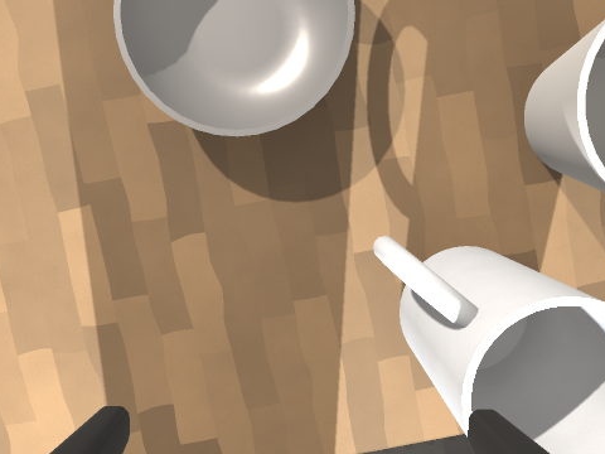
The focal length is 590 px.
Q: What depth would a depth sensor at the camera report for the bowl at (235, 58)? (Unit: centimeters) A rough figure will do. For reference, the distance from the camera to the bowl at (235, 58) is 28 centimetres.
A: 28 centimetres
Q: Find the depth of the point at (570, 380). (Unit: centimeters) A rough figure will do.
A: roughly 24 centimetres
